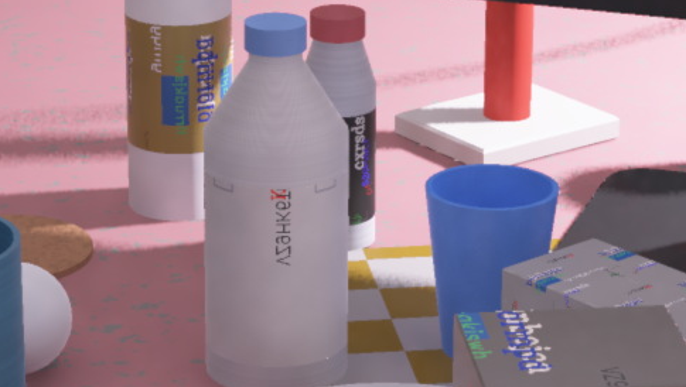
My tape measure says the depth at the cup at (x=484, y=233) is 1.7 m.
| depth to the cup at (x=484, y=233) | 1.7 m. |
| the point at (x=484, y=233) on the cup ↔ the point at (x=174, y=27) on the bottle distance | 0.3 m. |
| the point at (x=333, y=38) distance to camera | 1.9 m. |
